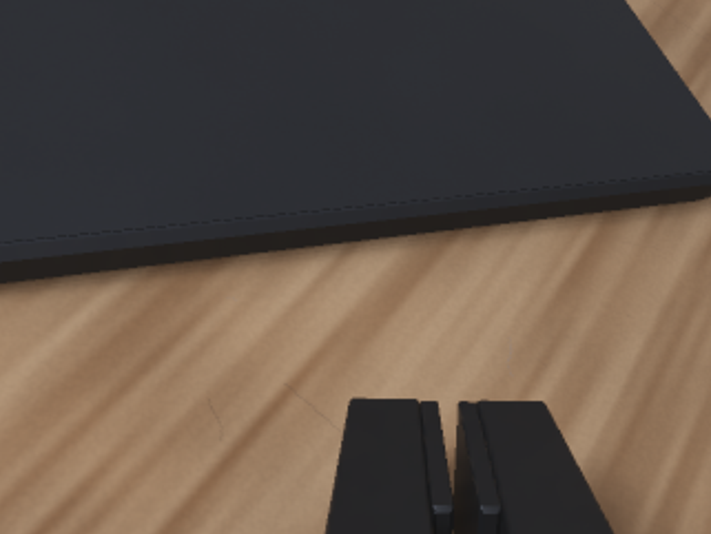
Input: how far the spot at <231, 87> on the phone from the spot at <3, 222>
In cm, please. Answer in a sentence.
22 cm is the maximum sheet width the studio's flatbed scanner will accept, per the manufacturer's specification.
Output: A string stretched from the spot at <231, 87> on the phone to the spot at <3, 222> would measure 4.6 cm.
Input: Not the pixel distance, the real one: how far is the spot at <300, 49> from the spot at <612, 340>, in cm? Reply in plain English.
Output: Straight-line distance, the spot at <300, 49> to the spot at <612, 340>: 7.4 cm.
